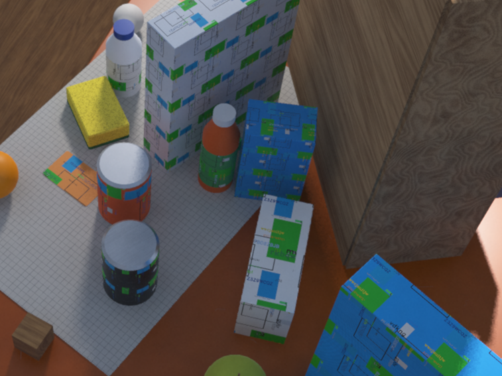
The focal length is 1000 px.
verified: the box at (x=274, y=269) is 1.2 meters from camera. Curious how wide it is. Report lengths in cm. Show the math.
Depth = 120.0 cm (your figure)
Edge pixels: (249, 263), (300, 274)
Size in pixels = sqrt((300 - 249)**2 + (274 - 263)**2) = 52 px
Real size = depth * size in pixels / focal length = 120.0 * 52 / 1000 = 6.2 cm
